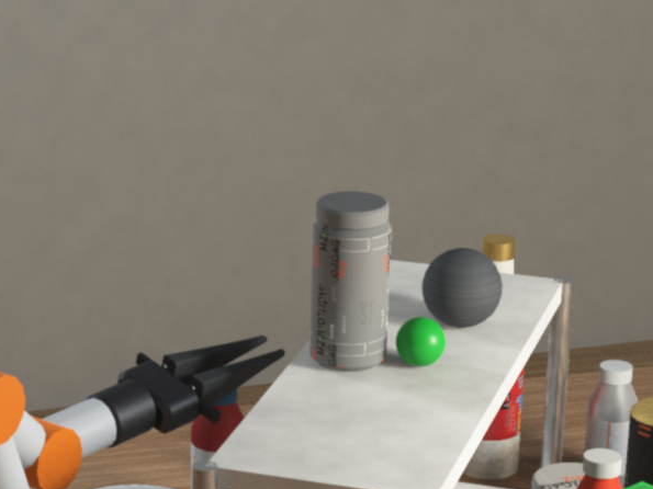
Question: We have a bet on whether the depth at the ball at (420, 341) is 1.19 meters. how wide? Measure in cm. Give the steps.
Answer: Distance ≈ 185.7 cm
Opposite edges: (396, 341), (445, 341)
Span in pixels = 445 - 396 = 49 px
Focal length ≈ 2330 px
Actual span = distance · span in pixels / focal length = 185.7 · 49 / 2330 = 3.9 cm
